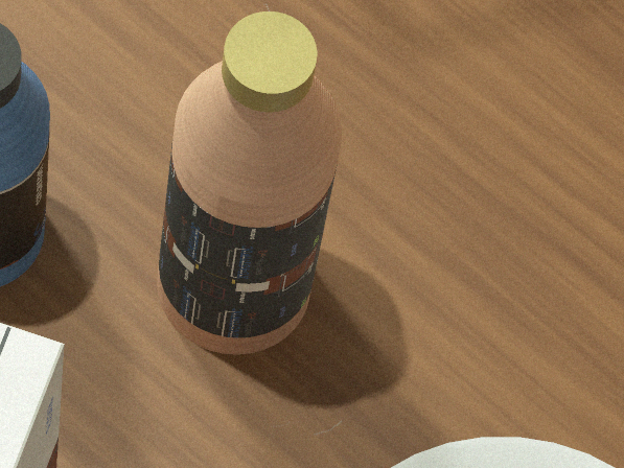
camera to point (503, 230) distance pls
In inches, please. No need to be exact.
It's roughly 54 inches from the lens.
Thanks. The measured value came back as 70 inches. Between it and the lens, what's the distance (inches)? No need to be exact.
It's 70 inches away.
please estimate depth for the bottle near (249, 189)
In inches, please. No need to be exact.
The camera is 63 inches from the bottle near (249, 189).
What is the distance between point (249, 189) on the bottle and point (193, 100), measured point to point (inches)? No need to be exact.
Straight line: 2 inches.
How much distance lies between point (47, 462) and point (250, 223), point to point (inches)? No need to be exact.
I get 6 inches.
